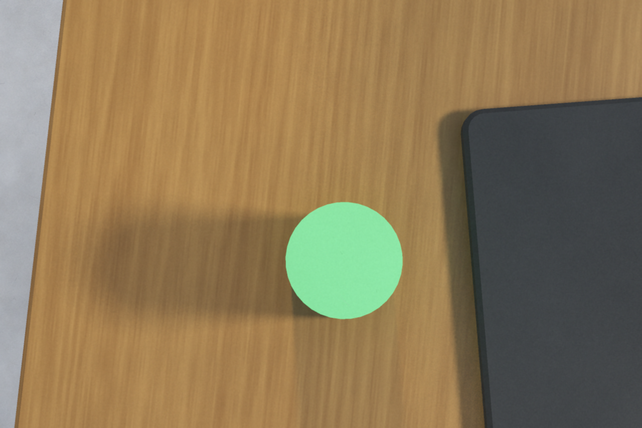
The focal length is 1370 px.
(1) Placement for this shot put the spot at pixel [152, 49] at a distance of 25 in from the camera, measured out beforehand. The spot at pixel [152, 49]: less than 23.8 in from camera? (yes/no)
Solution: No.
